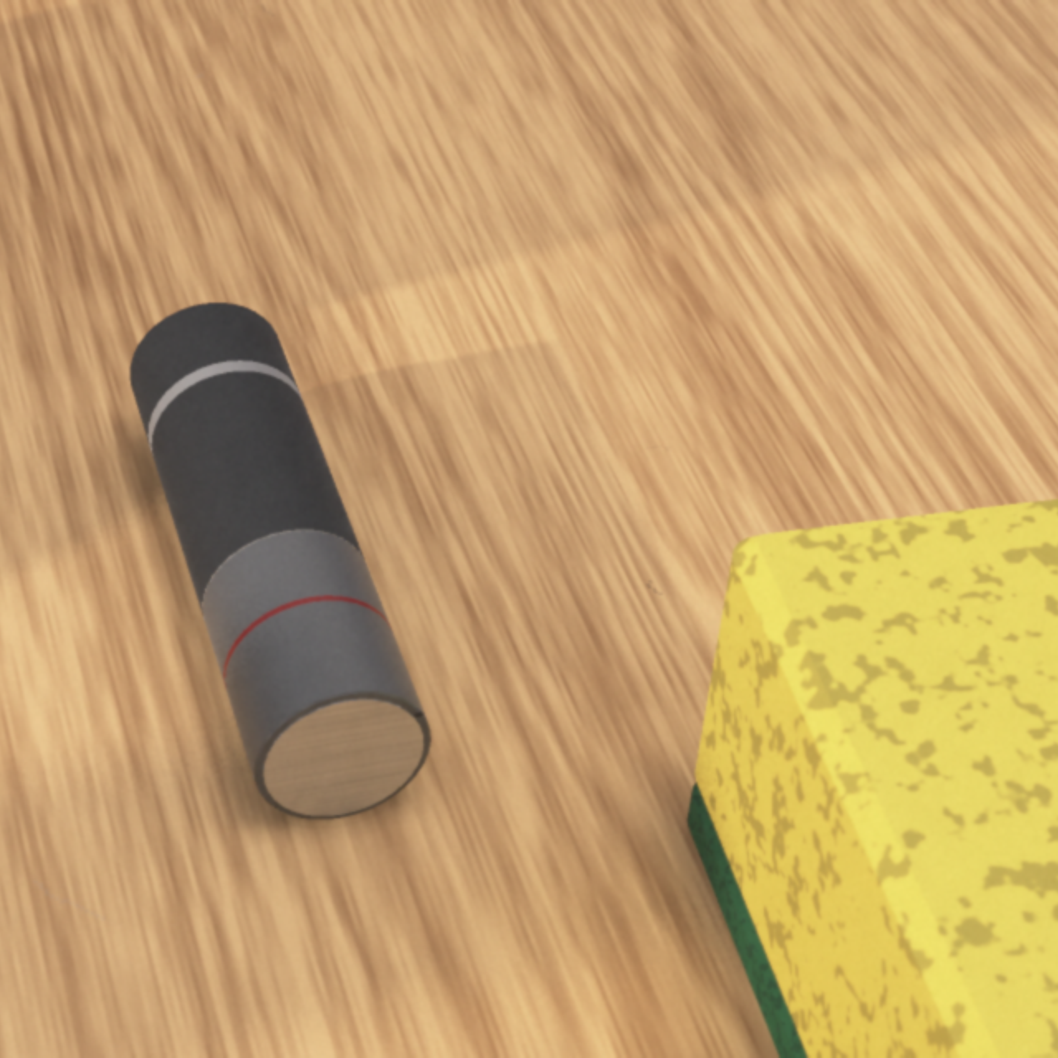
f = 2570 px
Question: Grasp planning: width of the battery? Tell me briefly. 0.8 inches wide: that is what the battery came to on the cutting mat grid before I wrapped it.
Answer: Width-wise, the battery comes in at 0.8 inches.

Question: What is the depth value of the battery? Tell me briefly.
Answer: The battery is at a depth of 11.7 inches.

